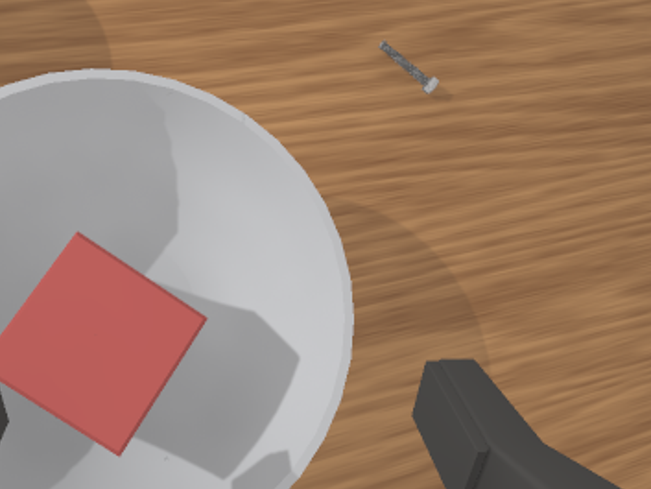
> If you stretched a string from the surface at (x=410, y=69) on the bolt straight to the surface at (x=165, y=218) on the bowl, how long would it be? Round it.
13 cm
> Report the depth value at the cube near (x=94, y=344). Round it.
12 cm
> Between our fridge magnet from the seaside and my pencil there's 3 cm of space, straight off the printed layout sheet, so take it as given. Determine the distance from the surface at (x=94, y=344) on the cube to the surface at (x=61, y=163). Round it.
7 cm
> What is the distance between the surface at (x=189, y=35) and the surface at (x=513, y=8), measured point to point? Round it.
16 cm
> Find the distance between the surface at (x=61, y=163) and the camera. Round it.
16 cm
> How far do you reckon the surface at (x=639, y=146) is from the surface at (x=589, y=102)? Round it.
3 cm
